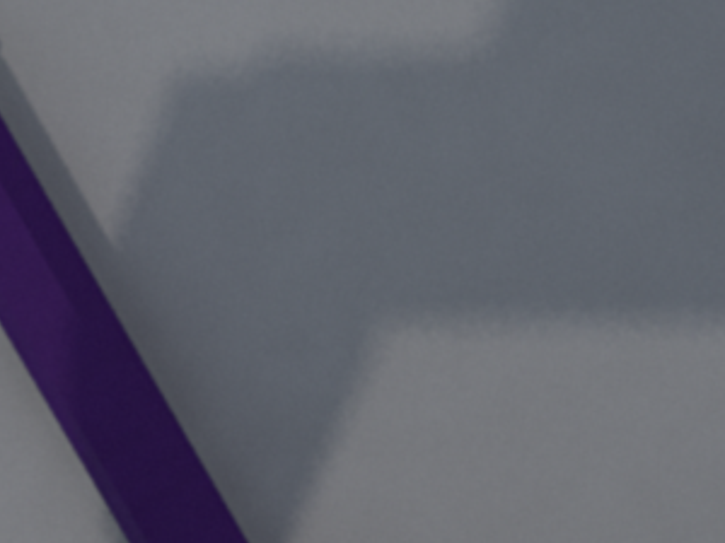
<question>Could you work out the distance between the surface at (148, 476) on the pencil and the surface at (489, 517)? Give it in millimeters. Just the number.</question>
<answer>34</answer>
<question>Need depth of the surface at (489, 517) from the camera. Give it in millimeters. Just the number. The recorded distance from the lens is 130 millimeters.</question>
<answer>130</answer>
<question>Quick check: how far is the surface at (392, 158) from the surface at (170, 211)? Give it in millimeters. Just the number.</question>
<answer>21</answer>
